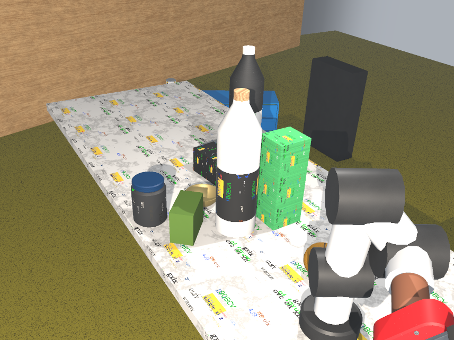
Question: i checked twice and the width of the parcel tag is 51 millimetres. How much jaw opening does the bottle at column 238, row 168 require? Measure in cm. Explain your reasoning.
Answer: Distance from the camera ≈ 93.7 cm
Edges: (217, 162), (259, 163)
Apparent span = √((259 - 217)² + (163 - 162)²) = 42 px
Focal length ≈ 470 px
Actual span = distance from the camera · apparent span / focal length = 93.7 · 42 / 470 = 8.4 cm
